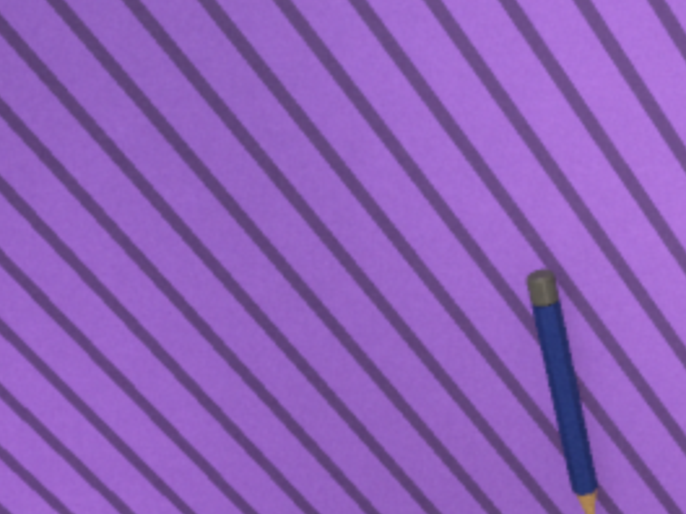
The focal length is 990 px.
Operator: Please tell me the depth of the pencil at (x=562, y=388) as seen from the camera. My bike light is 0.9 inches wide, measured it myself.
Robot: 14.5 inches
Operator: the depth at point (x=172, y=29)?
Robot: 13.9 inches
